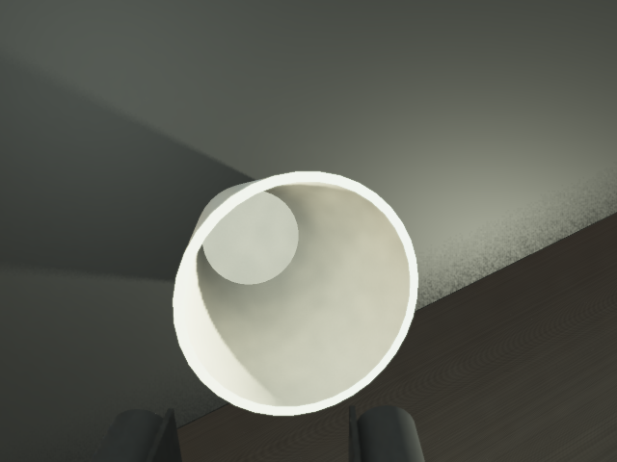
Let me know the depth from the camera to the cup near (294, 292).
8.6 inches
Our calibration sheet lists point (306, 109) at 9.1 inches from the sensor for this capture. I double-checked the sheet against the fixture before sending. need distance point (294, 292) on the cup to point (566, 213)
7.9 inches
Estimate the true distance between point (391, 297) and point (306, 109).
4.6 inches
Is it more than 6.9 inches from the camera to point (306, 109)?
yes
